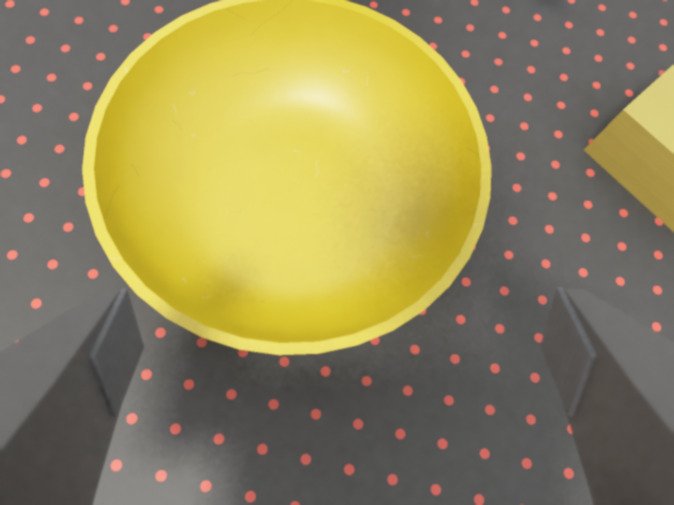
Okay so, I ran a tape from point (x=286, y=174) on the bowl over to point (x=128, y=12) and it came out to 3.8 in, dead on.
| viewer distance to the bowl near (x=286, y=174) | 8 in |
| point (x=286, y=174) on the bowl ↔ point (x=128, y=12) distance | 3.8 in |
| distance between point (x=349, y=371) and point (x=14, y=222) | 4.9 in |
